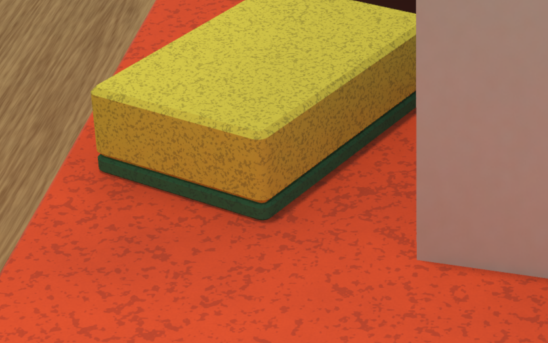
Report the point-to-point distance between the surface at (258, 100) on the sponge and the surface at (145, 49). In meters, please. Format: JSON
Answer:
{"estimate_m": 0.132}
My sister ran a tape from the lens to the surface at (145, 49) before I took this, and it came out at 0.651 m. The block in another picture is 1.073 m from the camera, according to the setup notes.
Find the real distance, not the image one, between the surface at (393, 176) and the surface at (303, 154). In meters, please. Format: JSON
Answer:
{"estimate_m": 0.035}
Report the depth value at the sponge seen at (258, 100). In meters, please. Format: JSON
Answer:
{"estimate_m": 0.53}
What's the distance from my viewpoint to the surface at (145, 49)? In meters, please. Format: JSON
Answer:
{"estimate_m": 0.651}
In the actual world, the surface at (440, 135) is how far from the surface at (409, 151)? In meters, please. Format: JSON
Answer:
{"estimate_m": 0.087}
